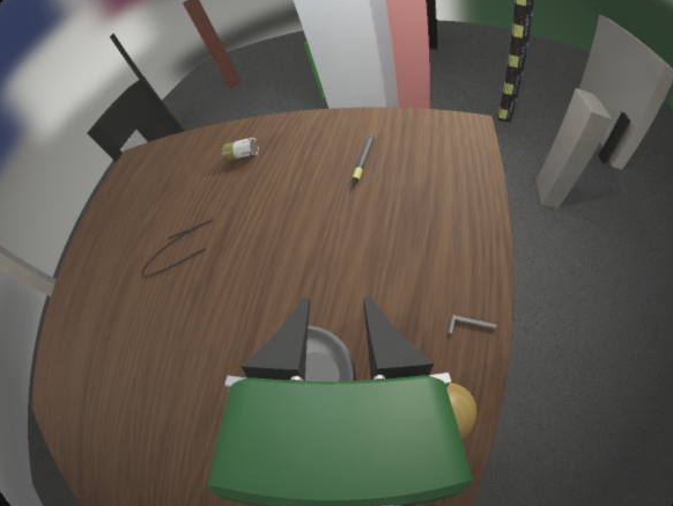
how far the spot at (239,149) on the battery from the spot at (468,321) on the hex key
About 17.1 inches apart.
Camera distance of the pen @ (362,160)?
Its depth is about 14 inches.
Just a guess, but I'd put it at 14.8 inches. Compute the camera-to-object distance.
Looks like 14 inches.
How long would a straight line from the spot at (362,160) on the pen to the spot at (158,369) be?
Straight line: 16.9 inches.
